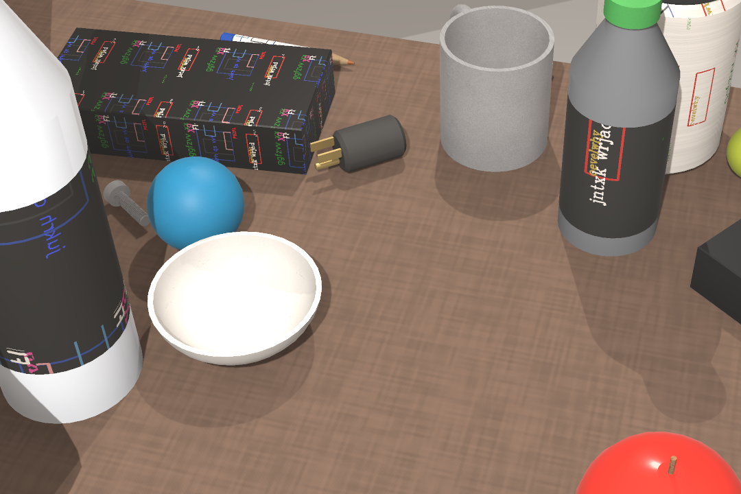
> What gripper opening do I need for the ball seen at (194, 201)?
~5.5 centimetres
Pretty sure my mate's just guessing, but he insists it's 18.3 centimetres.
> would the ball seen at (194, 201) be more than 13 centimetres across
no
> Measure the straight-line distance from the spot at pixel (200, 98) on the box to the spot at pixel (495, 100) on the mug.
~19 centimetres
